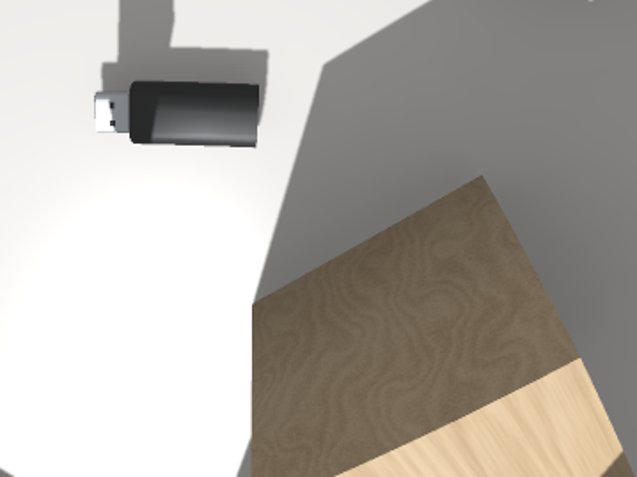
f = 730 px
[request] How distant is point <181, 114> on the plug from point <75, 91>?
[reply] 2.4 centimetres.
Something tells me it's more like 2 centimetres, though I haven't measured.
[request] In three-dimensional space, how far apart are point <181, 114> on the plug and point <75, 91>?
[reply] 2.4 centimetres.
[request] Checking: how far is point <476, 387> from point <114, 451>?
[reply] 11.8 centimetres.
